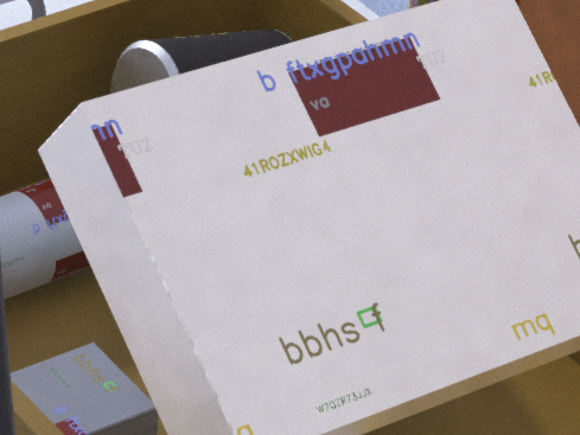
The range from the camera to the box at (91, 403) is 5 ft.
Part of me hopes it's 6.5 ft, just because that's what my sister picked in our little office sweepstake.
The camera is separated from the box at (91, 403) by 5 ft.
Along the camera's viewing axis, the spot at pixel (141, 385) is 5.2 ft out.
